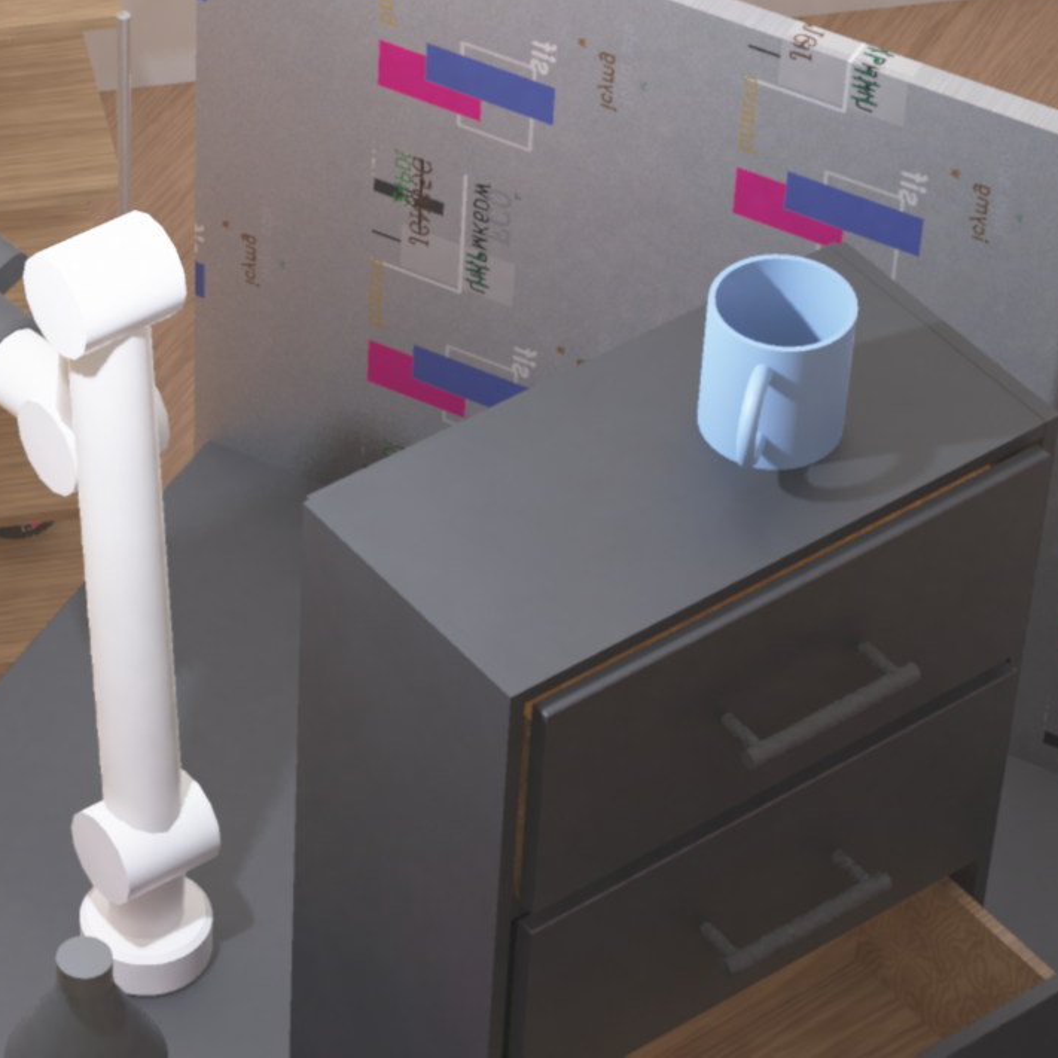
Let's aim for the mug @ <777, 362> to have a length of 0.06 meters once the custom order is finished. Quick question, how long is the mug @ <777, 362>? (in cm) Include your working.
Distance ~ 272.2 cm
Endpoints: (766, 468), (787, 256)
Size in the image = sqrt((787 - 766)**2 + (468 - 256)**2) = 213 px
Focal length ~ 5160 px
Actual size = distance * size in the image / focal length = 272.2 * 213 / 5160 = 11.2 cm
